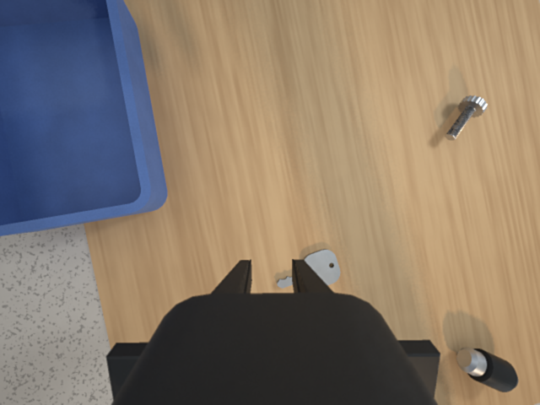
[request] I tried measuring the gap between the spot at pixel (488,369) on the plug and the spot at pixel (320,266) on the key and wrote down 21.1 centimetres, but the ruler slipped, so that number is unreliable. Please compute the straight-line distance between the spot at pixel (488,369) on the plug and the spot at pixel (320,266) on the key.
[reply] 15.3 centimetres
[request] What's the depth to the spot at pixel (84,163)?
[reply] 19.7 centimetres
